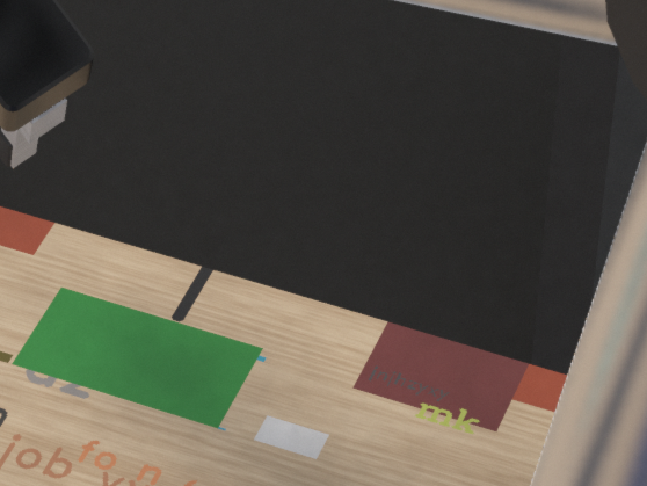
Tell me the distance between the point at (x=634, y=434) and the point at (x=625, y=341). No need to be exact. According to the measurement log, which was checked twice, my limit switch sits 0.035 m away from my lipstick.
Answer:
0.04 m
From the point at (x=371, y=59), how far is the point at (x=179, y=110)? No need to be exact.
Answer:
0.19 m
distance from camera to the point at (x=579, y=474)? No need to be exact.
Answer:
1 m
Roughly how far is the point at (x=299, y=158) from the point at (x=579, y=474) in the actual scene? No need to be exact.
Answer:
1.65 m
